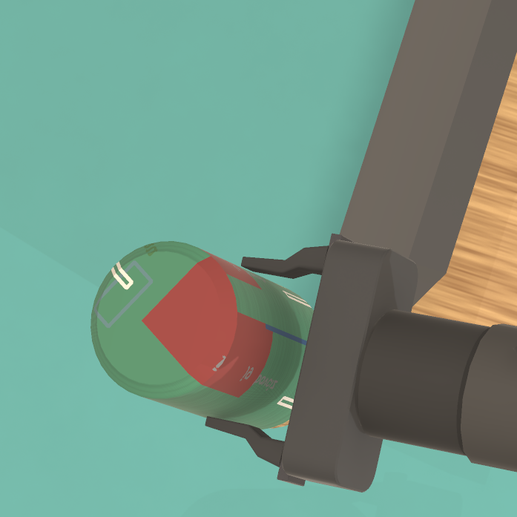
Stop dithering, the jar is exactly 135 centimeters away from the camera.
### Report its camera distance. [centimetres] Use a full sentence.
The depth of the jar is 135 centimeters.

